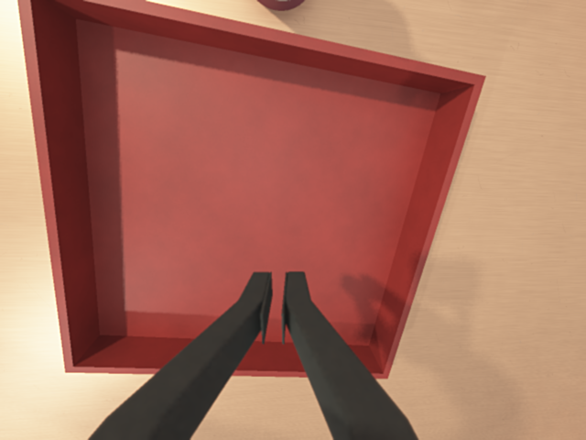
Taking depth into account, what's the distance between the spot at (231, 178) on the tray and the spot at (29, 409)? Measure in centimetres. 33.7cm
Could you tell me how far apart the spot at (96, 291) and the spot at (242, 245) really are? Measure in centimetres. 14.4cm
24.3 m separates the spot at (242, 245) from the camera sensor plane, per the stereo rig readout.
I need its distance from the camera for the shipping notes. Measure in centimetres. 24.3 m can't be right. It looks like about 24.3cm.
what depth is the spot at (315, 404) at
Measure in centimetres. 32cm
